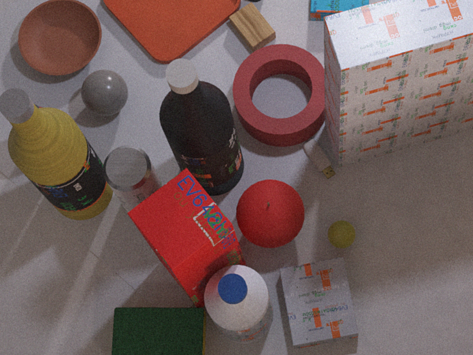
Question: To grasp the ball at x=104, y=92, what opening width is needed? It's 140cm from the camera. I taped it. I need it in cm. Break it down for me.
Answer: Depth ≈ 140.0 cm (from the question)
Opposite edges: (81, 92), (128, 92)
Apparent span = 128 - 81 = 47 px
Focal length ≈ 1100 px
Real span = depth * apparent span / focal length = 140.0 * 47 / 1100 = 6.0 cm
